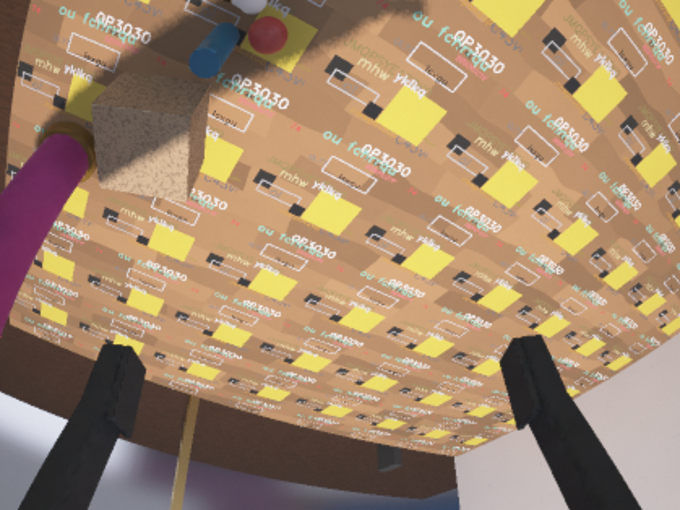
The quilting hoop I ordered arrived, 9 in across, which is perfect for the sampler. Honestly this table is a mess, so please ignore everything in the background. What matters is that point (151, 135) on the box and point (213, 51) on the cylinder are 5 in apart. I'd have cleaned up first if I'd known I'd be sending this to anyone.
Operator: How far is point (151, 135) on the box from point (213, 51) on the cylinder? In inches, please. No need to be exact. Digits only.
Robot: 5
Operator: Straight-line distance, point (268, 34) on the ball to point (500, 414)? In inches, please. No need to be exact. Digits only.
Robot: 48
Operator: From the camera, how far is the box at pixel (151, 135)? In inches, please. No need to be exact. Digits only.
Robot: 17
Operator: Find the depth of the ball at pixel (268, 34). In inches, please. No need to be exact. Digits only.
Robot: 16
